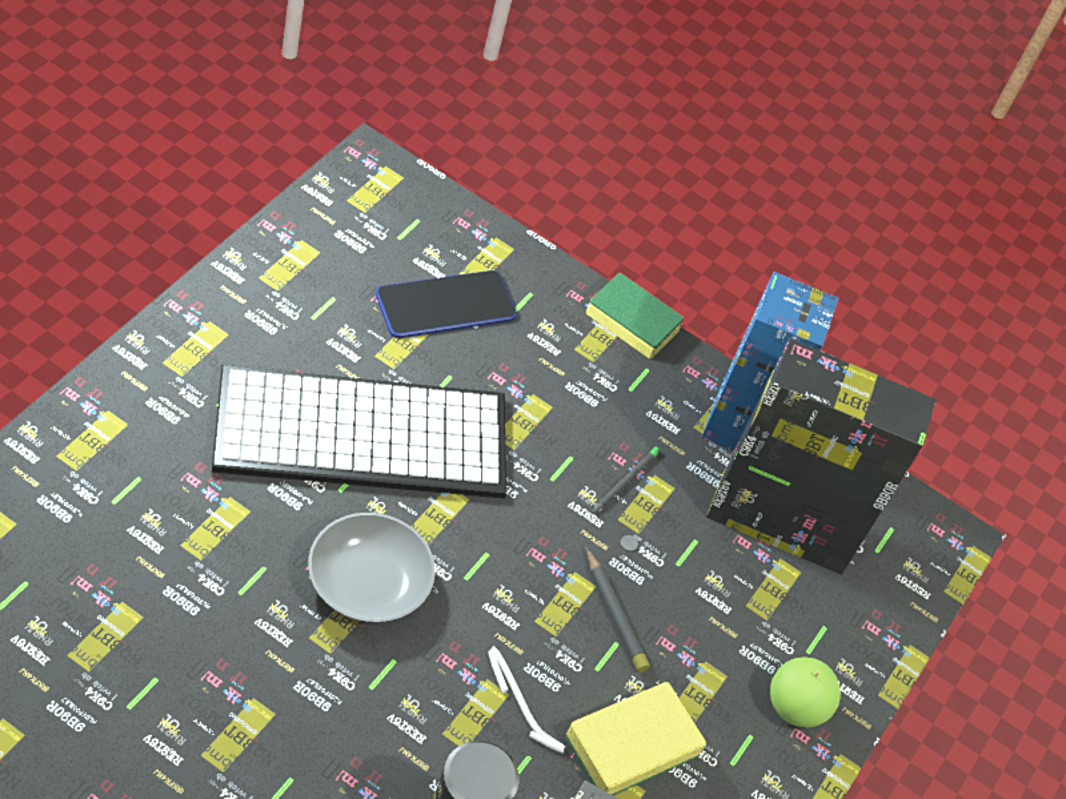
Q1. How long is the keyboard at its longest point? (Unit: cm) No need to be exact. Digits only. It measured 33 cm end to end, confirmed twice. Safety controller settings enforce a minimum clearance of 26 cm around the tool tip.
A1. 33

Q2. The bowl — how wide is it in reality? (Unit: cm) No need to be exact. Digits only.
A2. 14

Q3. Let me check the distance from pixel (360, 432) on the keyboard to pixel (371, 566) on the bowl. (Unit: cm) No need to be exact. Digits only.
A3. 17

